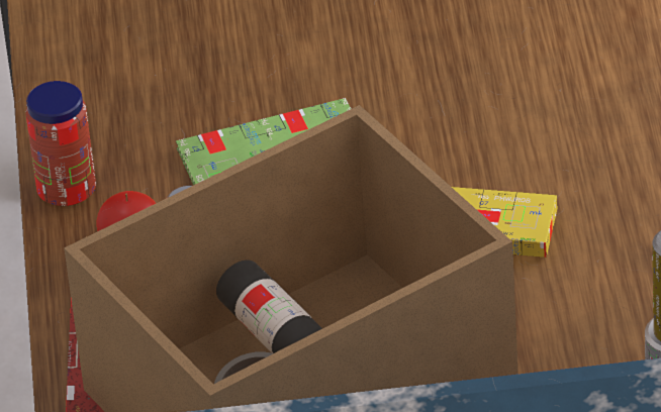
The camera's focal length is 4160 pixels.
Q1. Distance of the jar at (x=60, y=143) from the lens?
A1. 4.96 m

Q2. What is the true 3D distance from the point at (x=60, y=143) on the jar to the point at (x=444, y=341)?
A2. 0.6 m

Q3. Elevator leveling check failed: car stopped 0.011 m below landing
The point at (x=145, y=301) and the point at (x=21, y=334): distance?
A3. 1.49 m

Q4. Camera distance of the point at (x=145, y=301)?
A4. 4.75 m

